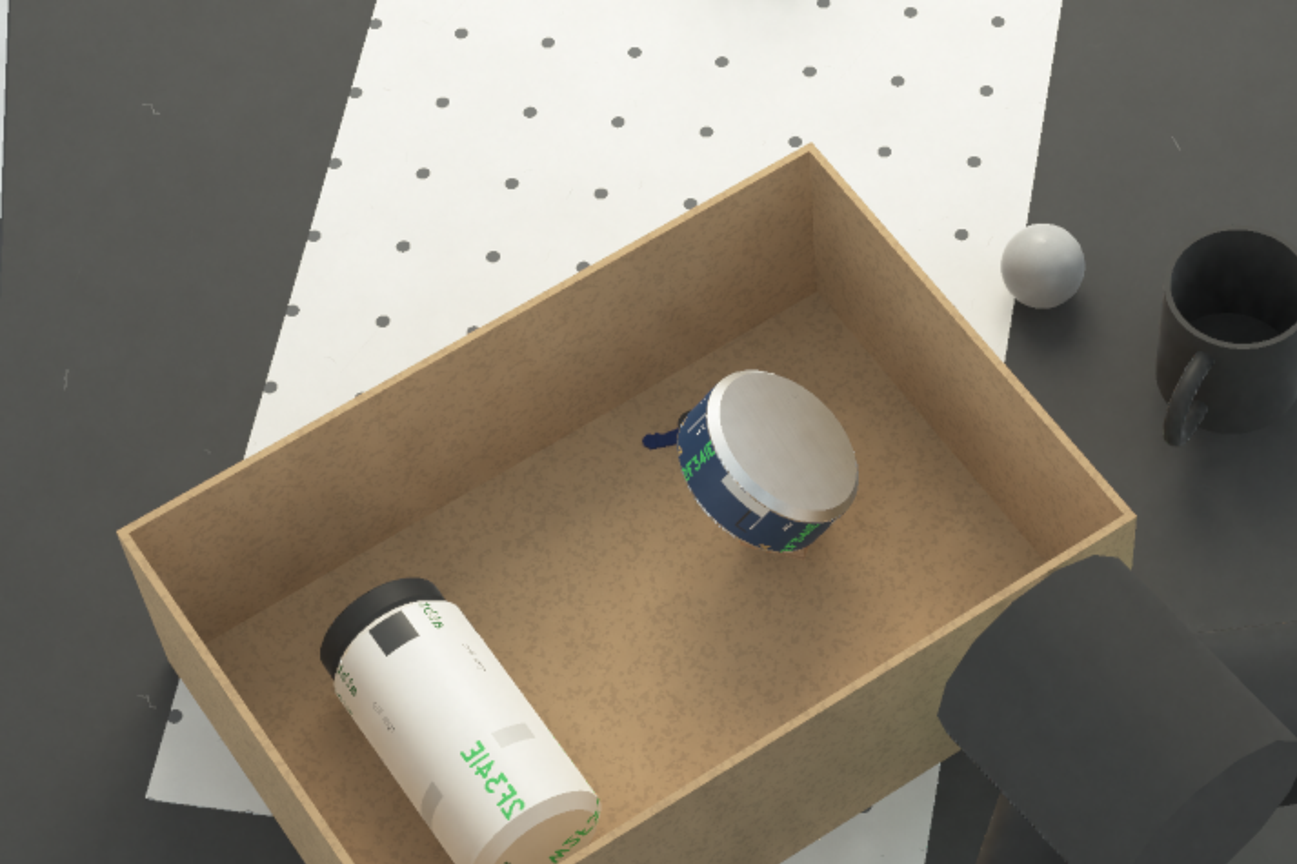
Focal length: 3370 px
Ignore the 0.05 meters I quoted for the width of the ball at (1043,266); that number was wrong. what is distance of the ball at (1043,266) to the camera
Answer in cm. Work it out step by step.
True size ~ 4.1 cm
Edges: (1001, 266), (1083, 266)
Apparent size = 1083 - 1001 = 82 px
Distance from the camera = focal length * true size / apparent size = 3370 * 4.1 / 82 = 168.5 cm
